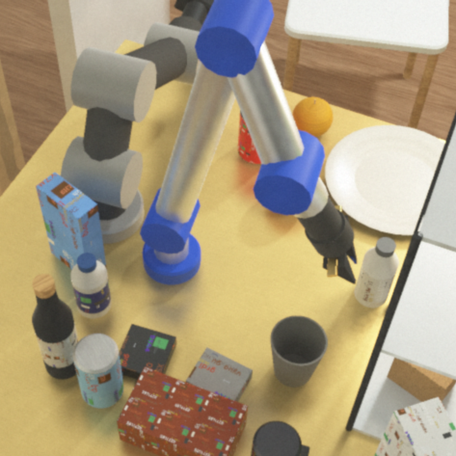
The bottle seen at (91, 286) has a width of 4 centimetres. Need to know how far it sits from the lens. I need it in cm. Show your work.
True span ≈ 4.0 cm (from the question)
Opposite edges: (74, 288), (108, 282)
Apparent span = √((108 - 74)² + (288 - 282)²) = 35 px
Focal length ≈ 840 px
Depth = focal length · true span / apparent span = 840 · 4.0 / 35 = 96.0 cm
